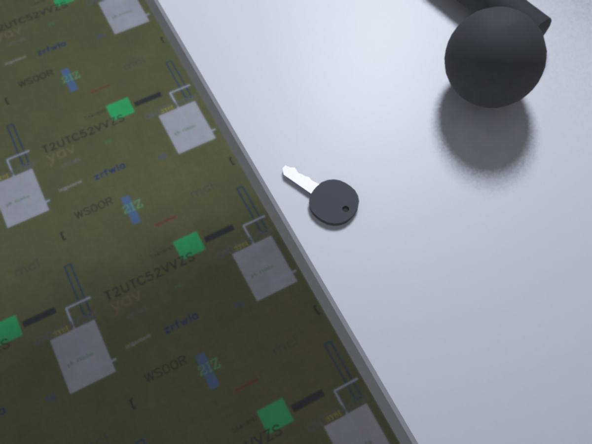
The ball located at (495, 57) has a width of 2.2 inches.
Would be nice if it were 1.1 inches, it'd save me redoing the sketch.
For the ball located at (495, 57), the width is 2.2 inches.
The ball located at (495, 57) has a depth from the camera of 14.2 inches.
